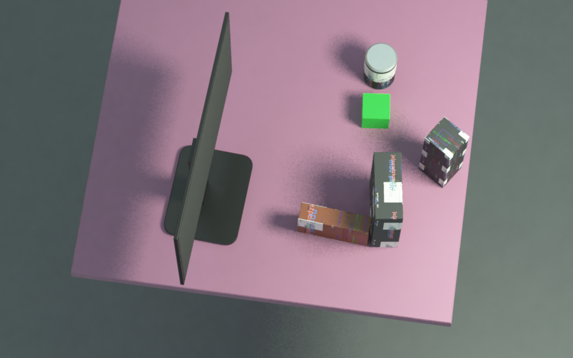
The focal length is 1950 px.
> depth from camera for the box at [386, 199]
4.24 m
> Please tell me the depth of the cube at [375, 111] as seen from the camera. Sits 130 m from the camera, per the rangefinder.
It looks closer to 4.46 m, so I'd double-check that 130 m.
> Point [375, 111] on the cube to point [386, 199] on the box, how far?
0.3 m
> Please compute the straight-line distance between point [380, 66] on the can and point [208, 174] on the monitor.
0.47 m
